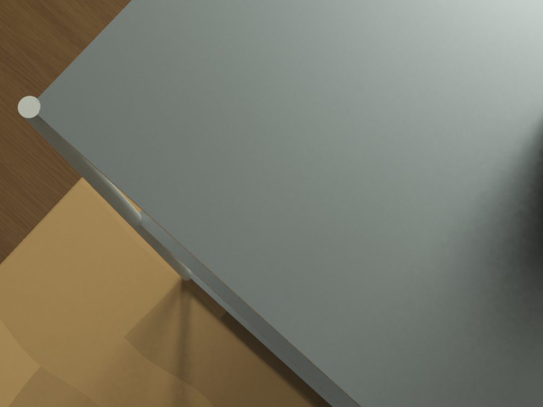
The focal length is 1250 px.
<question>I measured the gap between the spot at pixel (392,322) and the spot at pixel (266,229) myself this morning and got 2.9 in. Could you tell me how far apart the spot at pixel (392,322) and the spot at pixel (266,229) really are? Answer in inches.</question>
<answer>2.9 in.</answer>
